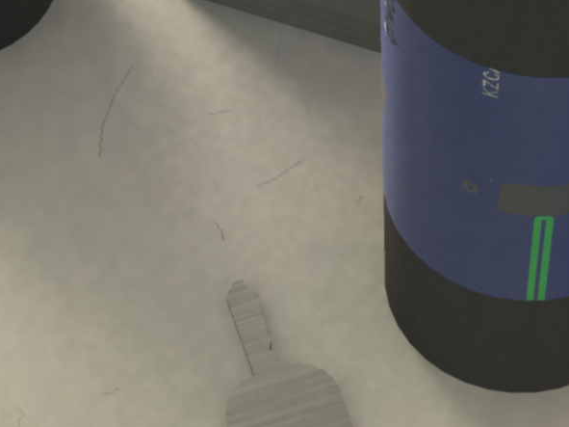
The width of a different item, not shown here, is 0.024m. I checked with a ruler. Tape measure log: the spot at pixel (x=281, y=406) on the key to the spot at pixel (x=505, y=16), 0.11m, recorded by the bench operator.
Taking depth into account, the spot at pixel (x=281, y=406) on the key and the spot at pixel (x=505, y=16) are 0.11m apart.
